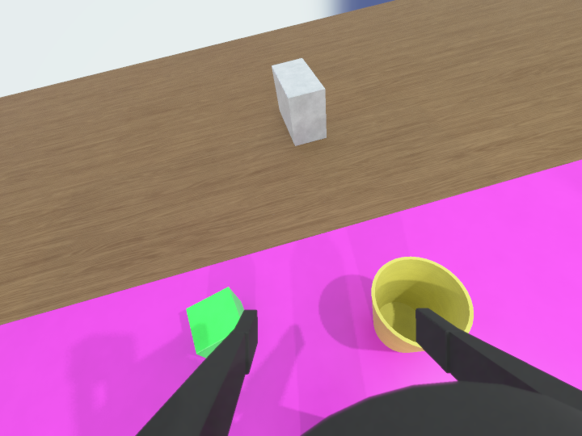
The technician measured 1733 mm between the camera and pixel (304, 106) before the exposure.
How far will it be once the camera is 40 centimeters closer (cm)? 133.3 centimeters.
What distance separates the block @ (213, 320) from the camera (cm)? ~27.3 centimeters.
